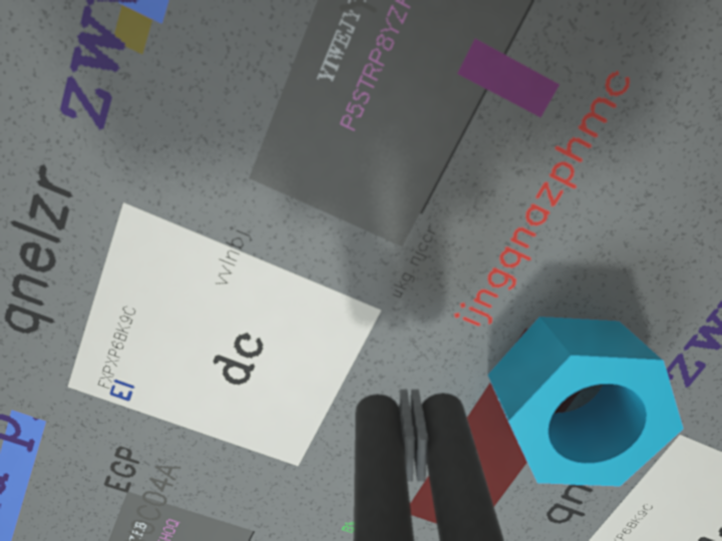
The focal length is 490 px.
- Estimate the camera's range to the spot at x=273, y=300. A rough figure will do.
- 5 inches
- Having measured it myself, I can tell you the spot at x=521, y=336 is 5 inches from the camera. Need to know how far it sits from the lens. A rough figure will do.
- 5 inches
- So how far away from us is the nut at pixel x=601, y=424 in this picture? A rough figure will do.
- 5 inches
